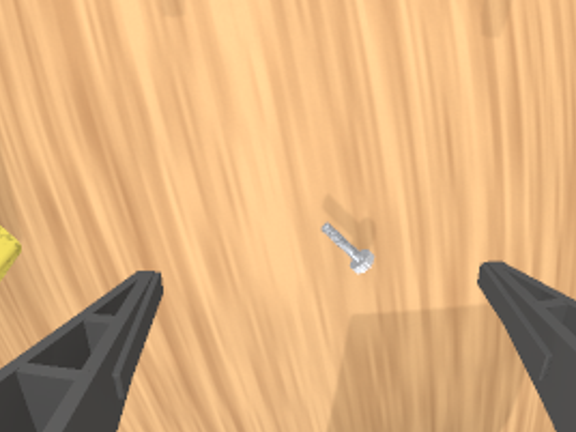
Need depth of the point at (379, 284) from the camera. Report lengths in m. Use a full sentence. Seen from the camera, the point at (379, 284) lies at a depth of 0.157 m.
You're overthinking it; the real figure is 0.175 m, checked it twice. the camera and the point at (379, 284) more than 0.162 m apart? Yes.
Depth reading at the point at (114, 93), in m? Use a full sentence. The point at (114, 93) is at a depth of 0.146 m.
